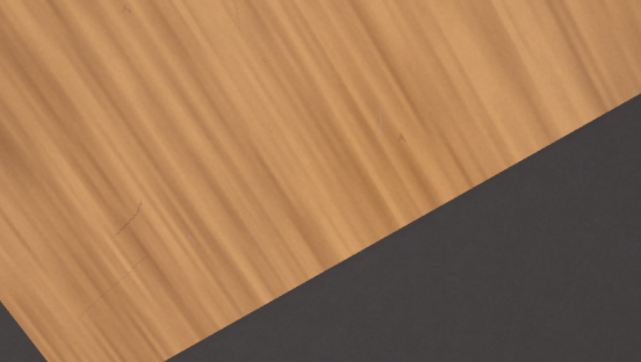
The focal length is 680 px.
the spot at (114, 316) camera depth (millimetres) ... 161
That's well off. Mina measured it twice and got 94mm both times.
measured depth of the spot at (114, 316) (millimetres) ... 94
